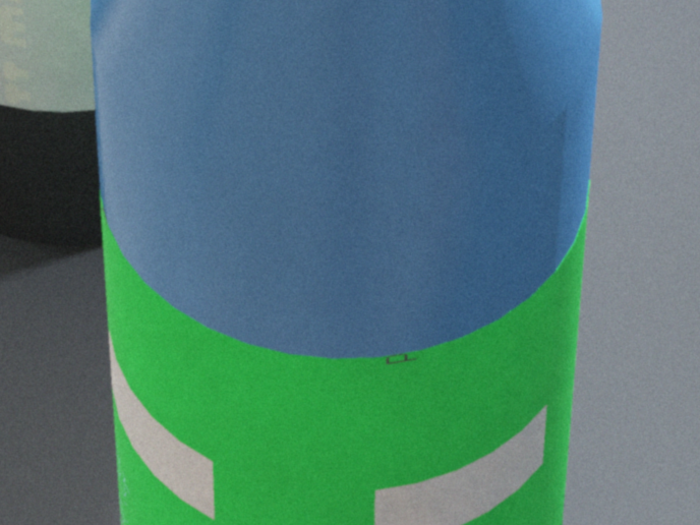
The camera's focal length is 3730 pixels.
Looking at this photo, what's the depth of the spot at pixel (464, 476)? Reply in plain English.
Estimated at 58.4 cm.

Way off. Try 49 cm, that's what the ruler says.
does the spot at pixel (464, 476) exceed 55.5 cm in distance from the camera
No

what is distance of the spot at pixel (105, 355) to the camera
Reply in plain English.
The camera is 63.1 cm from the spot at pixel (105, 355).

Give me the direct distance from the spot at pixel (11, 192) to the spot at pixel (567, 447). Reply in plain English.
I get 15.5 cm.

